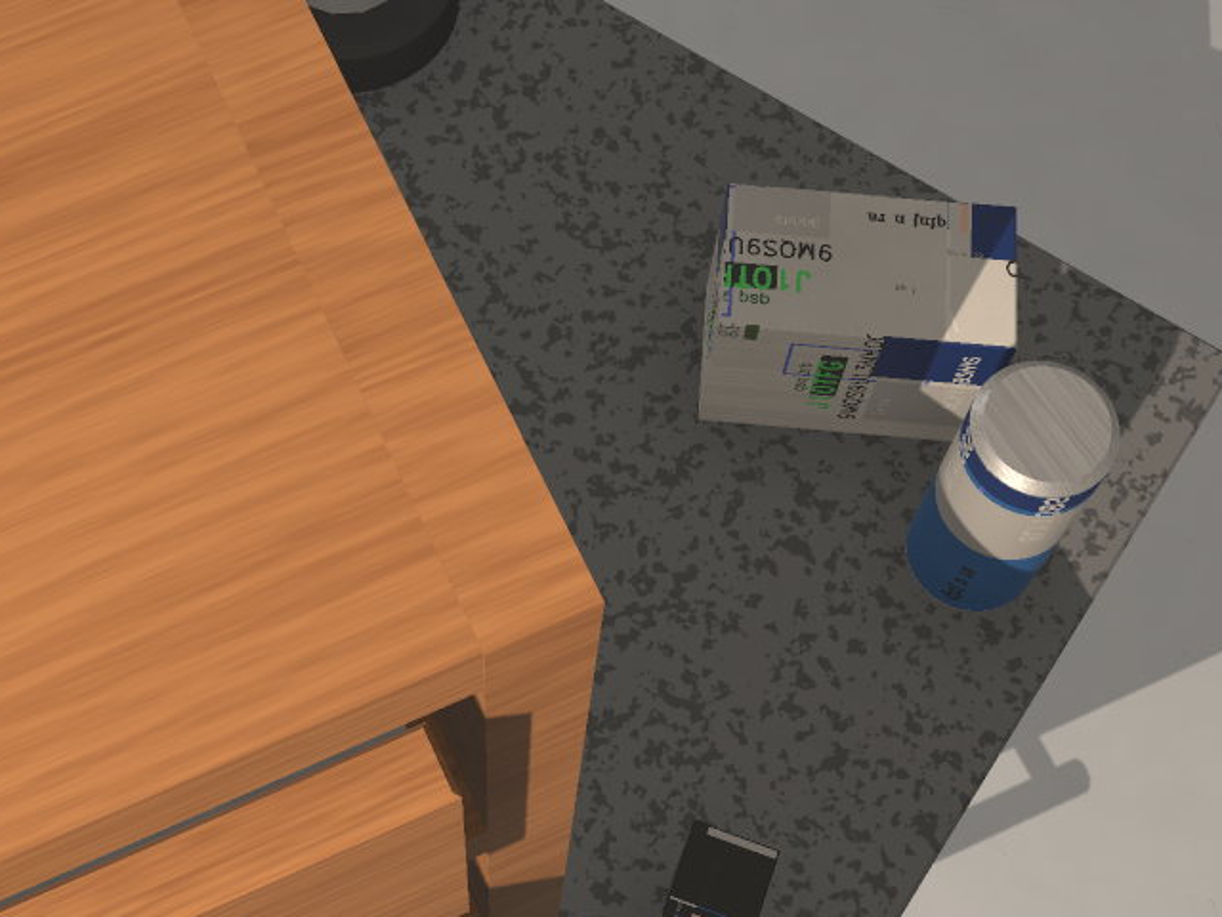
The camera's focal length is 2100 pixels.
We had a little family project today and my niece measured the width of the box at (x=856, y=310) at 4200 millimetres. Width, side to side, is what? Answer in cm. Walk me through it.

4200 millimetres can't be right, so I'll go by the picture.
Distance ≈ 81.5 cm
Endpoints: (707, 301), (1015, 326)
Apparent size = √((1015 − 707)² + (326 − 301)²) = 309 px
Real size = distance × apparent size ÷ focal length = 81.5 × 309 ÷ 2100 = 12.0 cm
